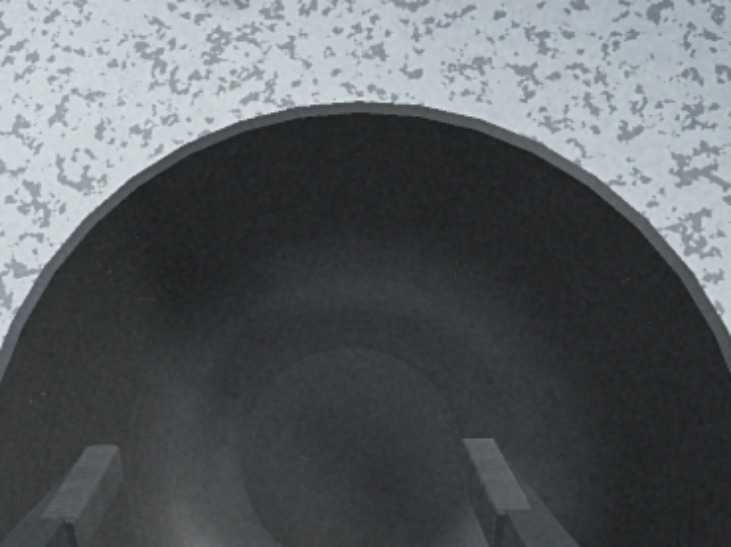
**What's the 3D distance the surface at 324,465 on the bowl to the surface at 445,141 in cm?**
9.7 centimetres

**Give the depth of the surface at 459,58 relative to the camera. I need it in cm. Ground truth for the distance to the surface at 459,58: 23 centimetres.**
23 centimetres

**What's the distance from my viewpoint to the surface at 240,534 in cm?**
16.8 centimetres

